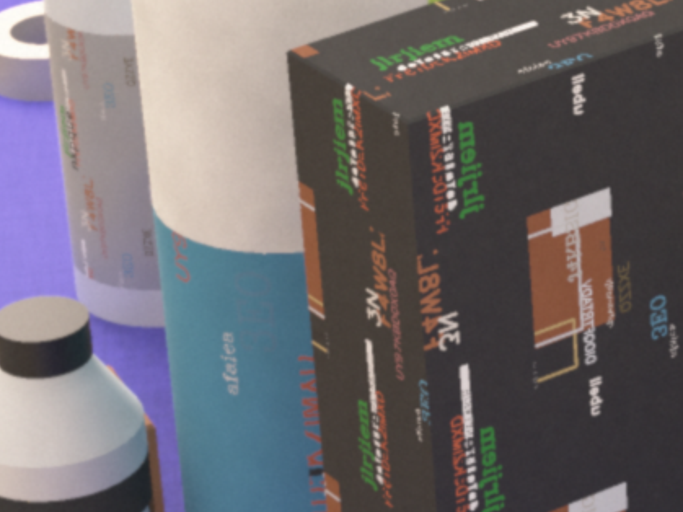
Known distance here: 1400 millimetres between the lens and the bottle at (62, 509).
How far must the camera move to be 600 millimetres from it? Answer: Going by the figure you gave, it's 800 millimetres.
